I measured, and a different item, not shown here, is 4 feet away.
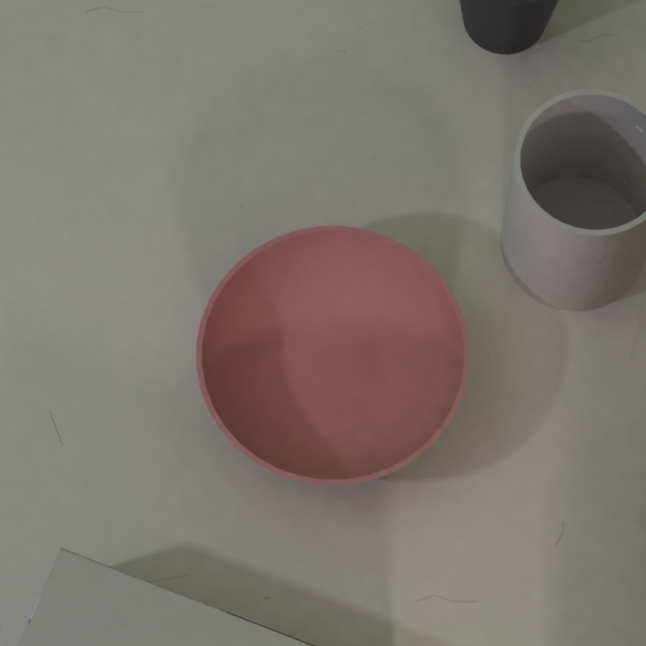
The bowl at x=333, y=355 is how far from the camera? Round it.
4 feet

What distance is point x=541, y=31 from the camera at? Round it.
5 feet

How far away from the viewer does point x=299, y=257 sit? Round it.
4 feet

